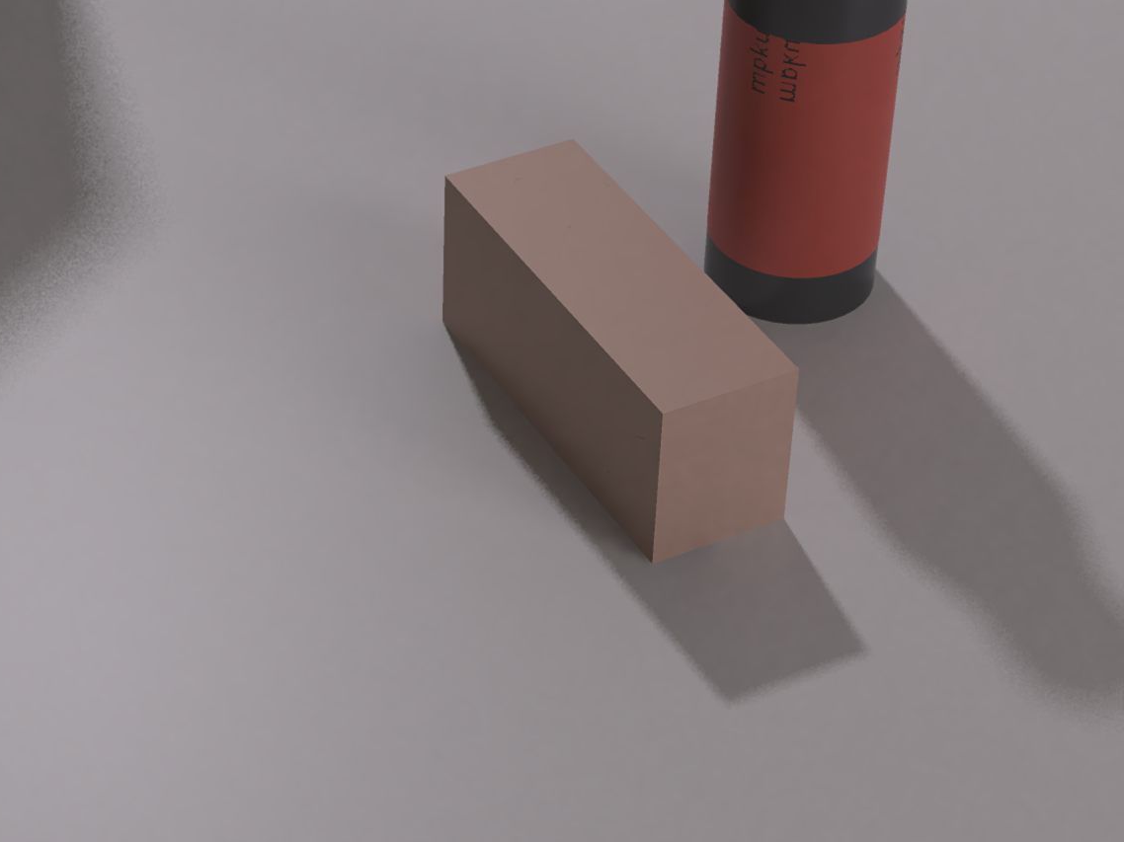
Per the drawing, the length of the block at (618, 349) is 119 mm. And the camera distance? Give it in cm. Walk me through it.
Real size = 11.9 cm, as given
Opposite edges: (468, 168), (773, 521)
Size in pixels = √((773 − 468)² + (521 − 168)²) = 467 px
Focal length ≈ 3340 px
Distance from the camera = focal length × real size / size in pixels = 3340 × 11.9 / 467 = 85.1 cm
